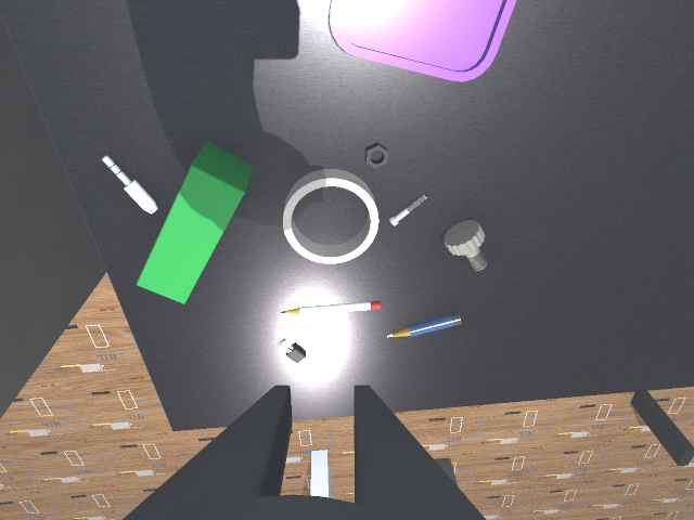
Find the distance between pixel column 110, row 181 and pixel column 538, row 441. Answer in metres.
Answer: 1.947 m
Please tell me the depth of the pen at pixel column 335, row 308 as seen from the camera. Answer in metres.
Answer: 0.492 m
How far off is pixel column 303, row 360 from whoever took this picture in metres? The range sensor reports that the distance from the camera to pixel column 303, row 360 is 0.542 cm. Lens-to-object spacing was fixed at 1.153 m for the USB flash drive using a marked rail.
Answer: Roughly 0.542 m. The 0.542 cm figure must have the wrong number or unit.
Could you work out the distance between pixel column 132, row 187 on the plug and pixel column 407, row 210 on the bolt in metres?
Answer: 0.258 m
